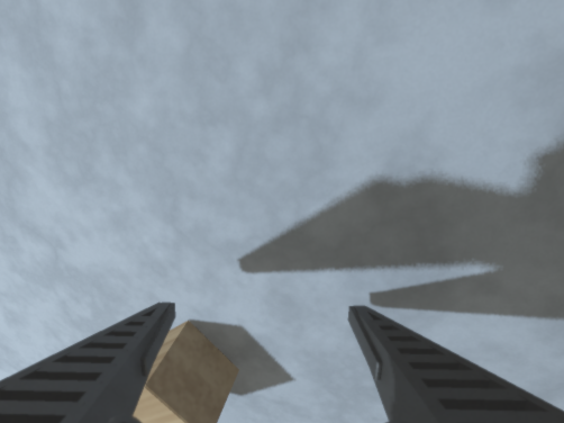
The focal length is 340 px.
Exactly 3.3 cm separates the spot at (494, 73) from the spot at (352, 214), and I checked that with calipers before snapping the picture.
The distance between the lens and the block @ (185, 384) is 9.1 cm.
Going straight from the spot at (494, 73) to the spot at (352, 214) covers 3.3 cm.
